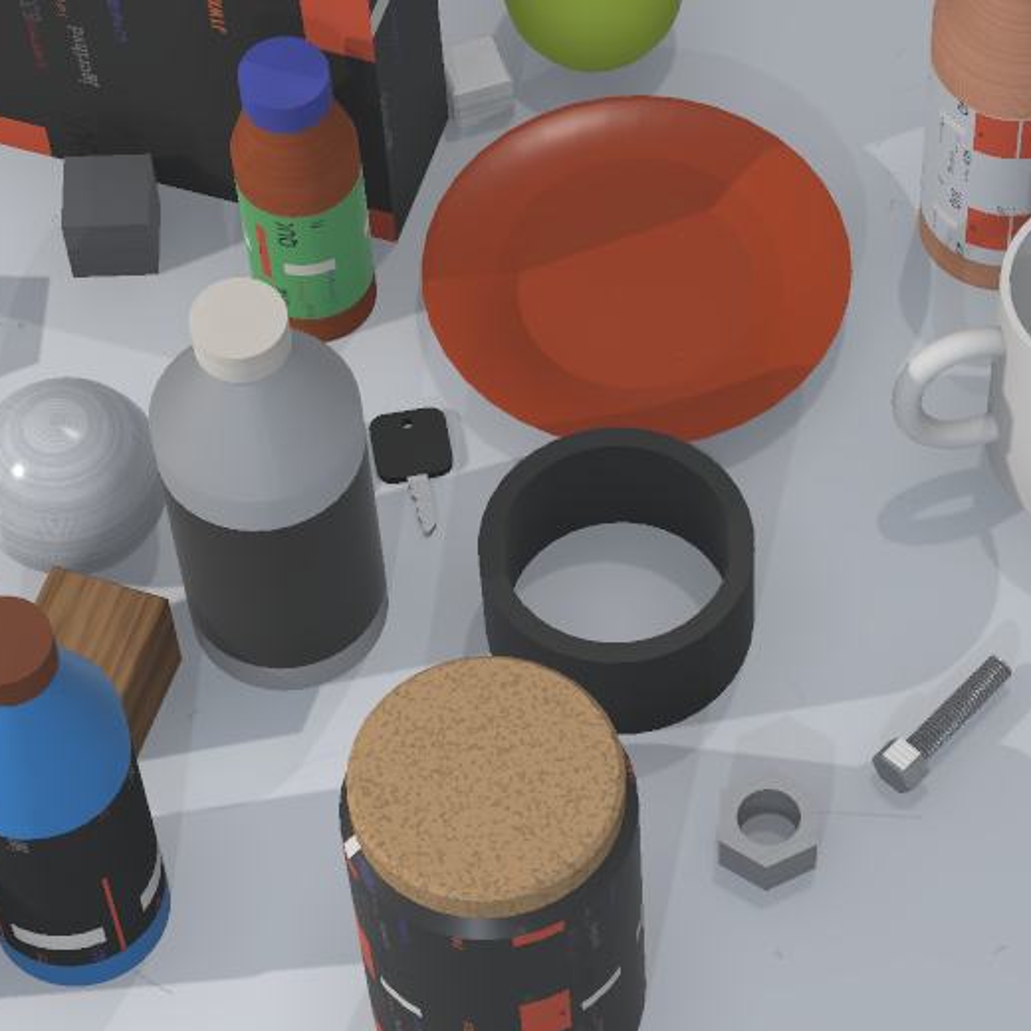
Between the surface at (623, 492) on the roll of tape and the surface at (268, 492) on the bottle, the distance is 16 centimetres.
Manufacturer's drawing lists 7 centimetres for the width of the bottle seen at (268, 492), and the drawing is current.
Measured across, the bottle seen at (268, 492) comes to 7 centimetres.
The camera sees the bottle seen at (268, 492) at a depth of 137 centimetres.
